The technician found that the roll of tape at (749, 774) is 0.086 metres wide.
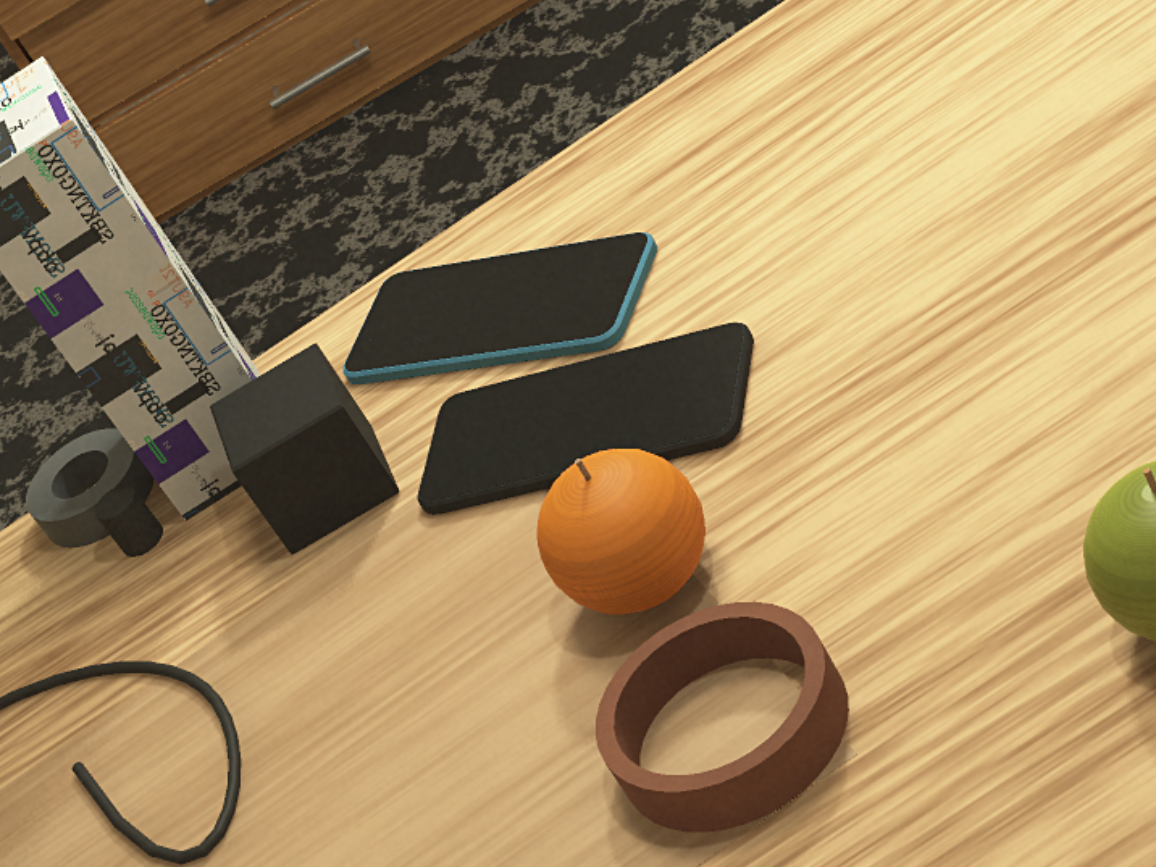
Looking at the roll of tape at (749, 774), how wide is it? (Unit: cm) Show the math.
Physical span = 8.6 cm (from the question)
There's nothing to calculate: the width is 8.6 cm.
